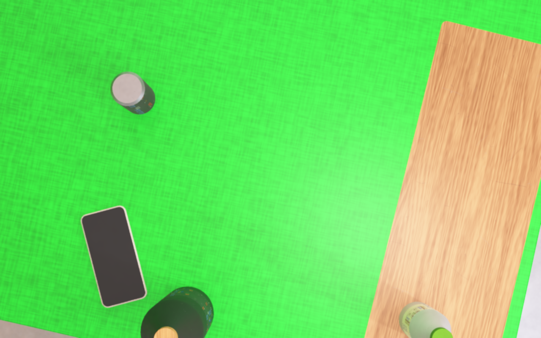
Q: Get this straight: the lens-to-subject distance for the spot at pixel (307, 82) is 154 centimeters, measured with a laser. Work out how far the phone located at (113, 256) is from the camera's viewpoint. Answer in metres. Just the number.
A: 1.52
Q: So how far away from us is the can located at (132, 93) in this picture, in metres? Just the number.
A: 1.41
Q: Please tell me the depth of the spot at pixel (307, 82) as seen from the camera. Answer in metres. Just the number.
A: 1.54
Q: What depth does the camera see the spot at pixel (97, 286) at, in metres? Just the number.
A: 1.52
